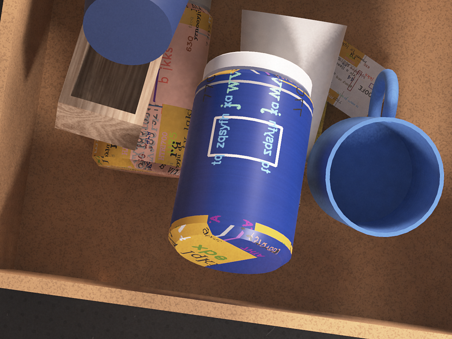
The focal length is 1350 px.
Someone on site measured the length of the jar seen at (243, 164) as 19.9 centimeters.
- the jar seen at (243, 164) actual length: 19.9 centimeters
